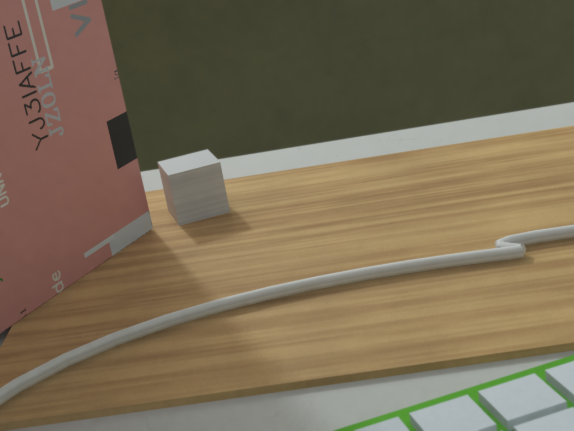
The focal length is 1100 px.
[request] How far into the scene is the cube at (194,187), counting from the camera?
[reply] 466 millimetres
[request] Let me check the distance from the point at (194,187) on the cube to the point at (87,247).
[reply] 57 millimetres
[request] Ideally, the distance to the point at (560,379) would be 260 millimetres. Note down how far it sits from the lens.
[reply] 276 millimetres
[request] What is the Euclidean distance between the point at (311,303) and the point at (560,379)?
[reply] 117 millimetres
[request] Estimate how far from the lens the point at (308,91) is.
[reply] 900 millimetres
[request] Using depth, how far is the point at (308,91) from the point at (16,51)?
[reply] 519 millimetres
